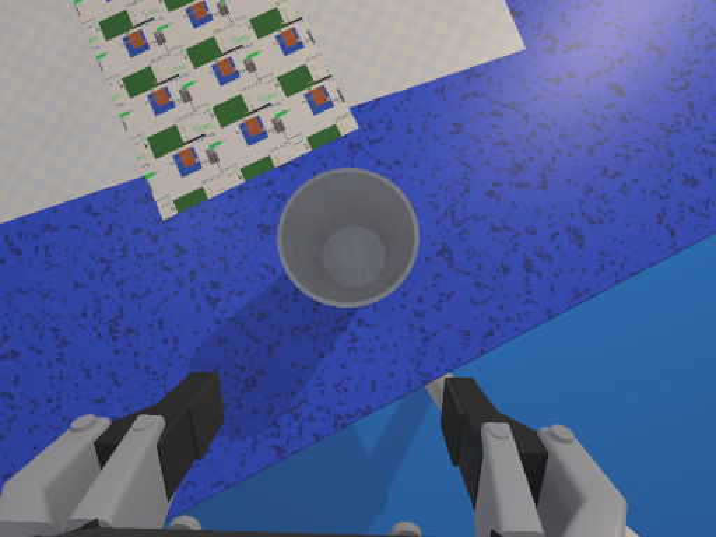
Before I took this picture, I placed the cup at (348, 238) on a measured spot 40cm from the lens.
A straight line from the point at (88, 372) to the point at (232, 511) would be 154.1cm long.
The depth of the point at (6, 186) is 42.9cm.
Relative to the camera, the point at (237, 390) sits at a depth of 38.9cm.
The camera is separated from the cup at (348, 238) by 40cm.
